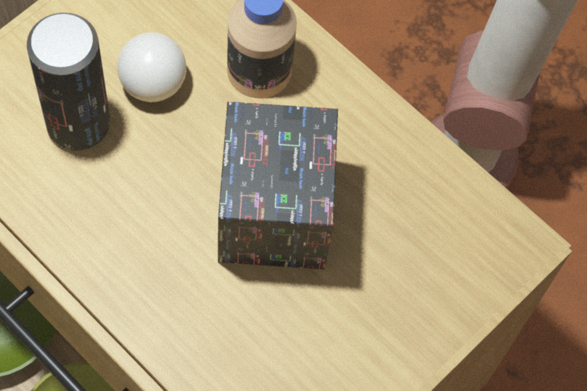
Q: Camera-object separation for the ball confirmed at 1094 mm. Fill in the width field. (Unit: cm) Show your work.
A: Distance ≈ 109.4 cm (given)
Opposite edges: (117, 67), (186, 67)
Span in pixels = 186 − 117 = 69 px
Focal length ≈ 1350 px
Real span = distance × span in pixels ÷ focal length = 109.4 × 69 ÷ 1350 = 5.6 cm
